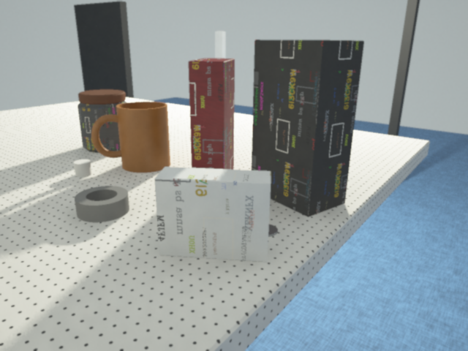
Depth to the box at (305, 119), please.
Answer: Estimated at 373 mm.
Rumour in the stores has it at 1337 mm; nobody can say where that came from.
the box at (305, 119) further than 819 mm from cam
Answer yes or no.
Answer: no
